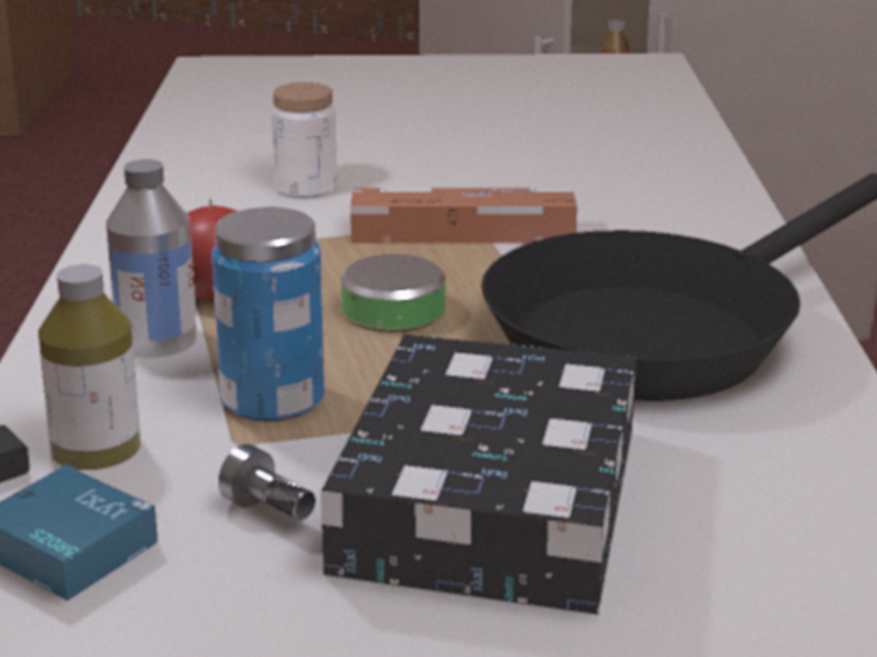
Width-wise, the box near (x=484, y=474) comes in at 16.6 cm.
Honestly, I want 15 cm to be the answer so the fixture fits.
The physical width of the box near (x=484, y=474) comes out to 16.6 cm.
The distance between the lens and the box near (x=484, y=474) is 86.1 cm.
